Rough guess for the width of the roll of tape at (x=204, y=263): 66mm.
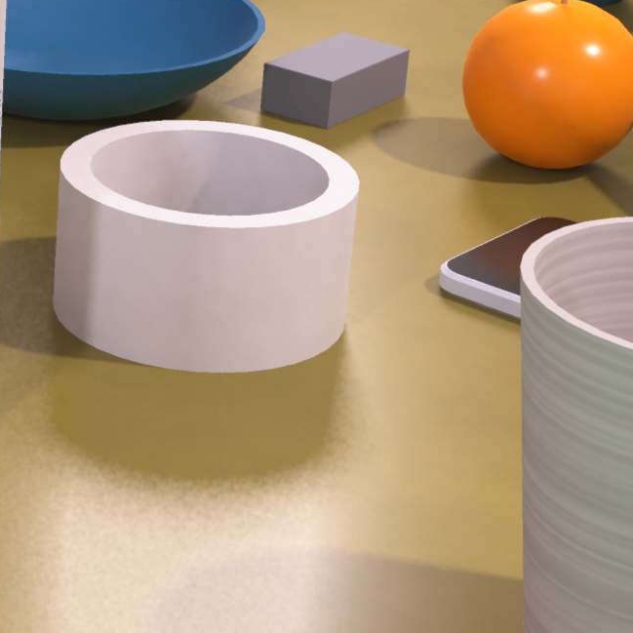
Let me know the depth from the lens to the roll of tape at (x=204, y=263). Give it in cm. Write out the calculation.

Actual size ≈ 9.3 cm
Edges: (56, 231), (350, 261)
Apparent size = sqrt((350 - 56)^2 + (261 - 231)^2) = 296 px
Focal length ≈ 2340 px
Distance = focal length * actual size / apparent size = 2340 * 9.3 / 296 = 73.5 cm
